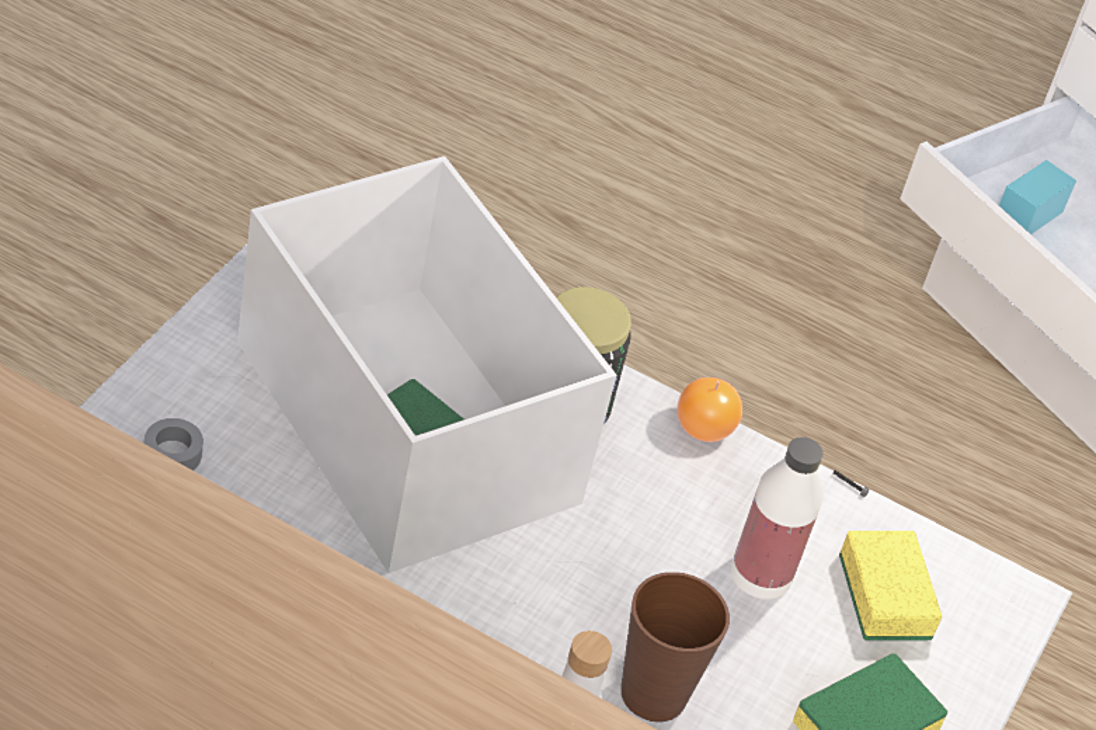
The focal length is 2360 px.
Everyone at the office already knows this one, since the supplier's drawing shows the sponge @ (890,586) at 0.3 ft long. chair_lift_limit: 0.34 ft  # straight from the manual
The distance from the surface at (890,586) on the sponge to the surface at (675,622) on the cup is 0.6 ft.
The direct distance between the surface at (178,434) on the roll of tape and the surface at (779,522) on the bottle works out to 1.6 ft.
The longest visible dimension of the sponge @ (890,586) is 0.3 ft.
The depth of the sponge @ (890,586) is 6 ft.
